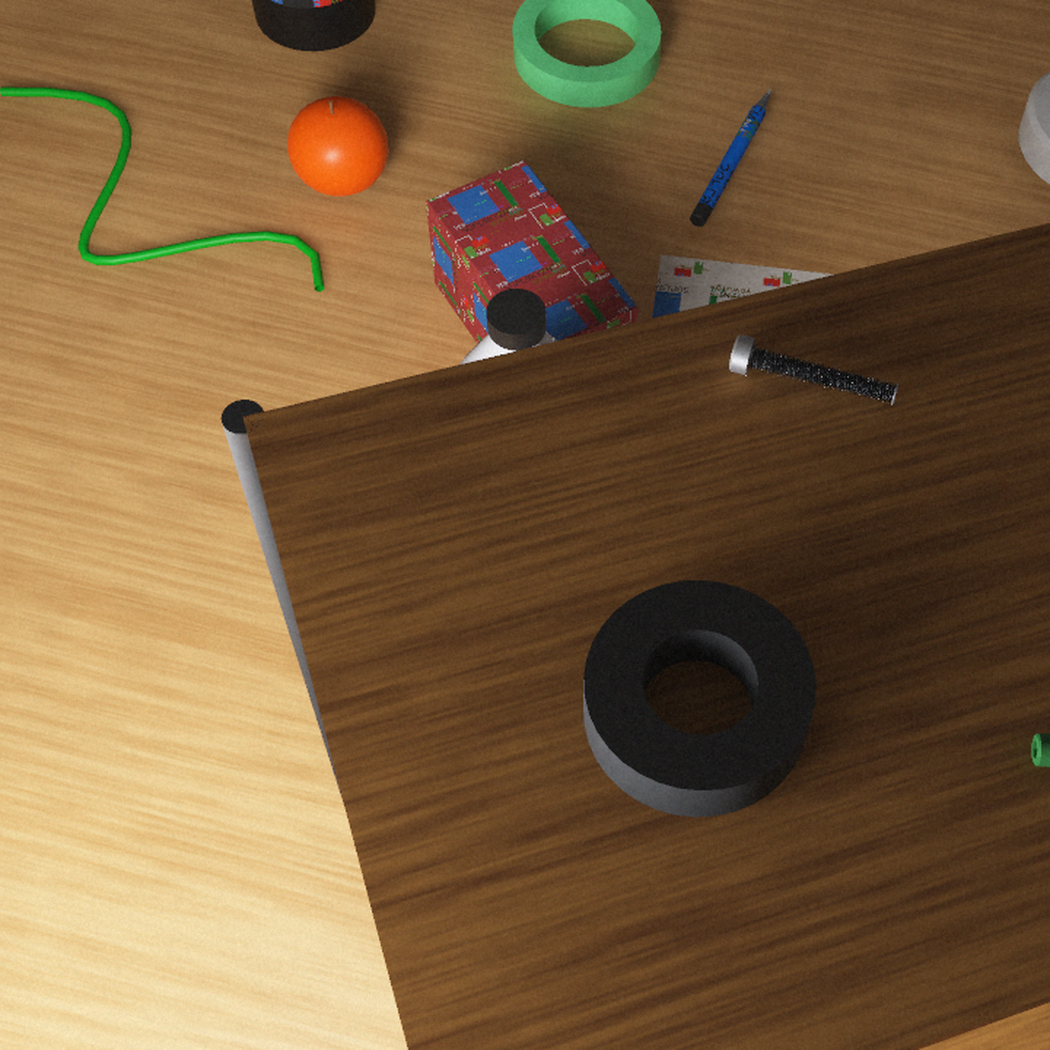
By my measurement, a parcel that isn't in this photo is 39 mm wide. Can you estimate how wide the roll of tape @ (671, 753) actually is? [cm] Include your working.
Depth ≈ 45.5 cm
Edge pixels: (584, 698), (814, 698)
Size in the image = 814 − 584 = 230 px
Focal length ≈ 1650 px
Actual size = depth × size in the image ÷ focal length = 45.5 × 230 ÷ 1650 = 6.3 cm
